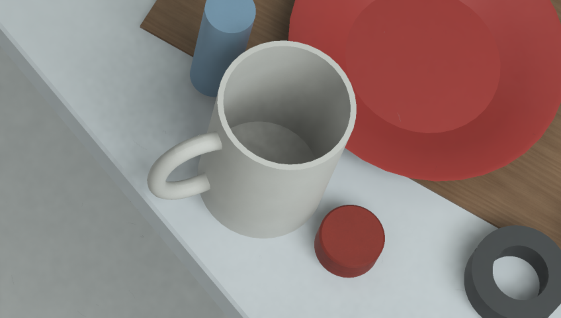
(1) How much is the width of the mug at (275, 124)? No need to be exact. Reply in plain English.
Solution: Measured across, the mug at (275, 124) comes to 7cm.
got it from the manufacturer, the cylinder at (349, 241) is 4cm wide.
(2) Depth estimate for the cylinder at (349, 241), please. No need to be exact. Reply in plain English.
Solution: The camera sees the cylinder at (349, 241) at a depth of 112cm.
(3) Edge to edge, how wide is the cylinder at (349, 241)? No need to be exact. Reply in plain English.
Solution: Measured across, the cylinder at (349, 241) comes to 4cm.
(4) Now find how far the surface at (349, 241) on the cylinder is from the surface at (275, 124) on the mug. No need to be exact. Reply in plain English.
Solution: Going straight from the surface at (275, 124) on the mug to the surface at (349, 241) on the cylinder covers 9cm.
